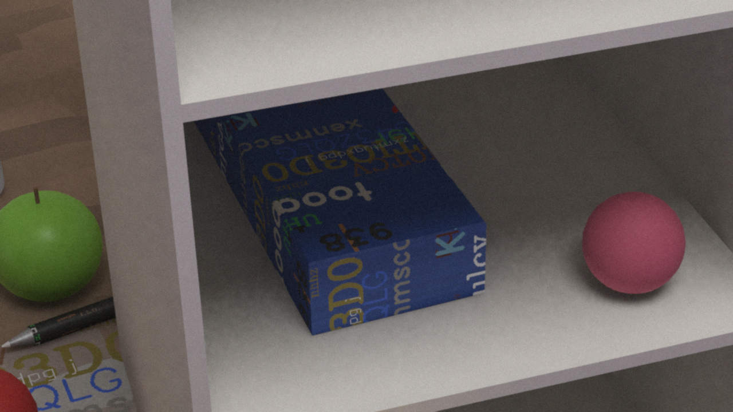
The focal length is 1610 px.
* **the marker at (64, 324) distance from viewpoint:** 91 cm.
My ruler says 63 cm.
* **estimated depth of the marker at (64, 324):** 63 cm.
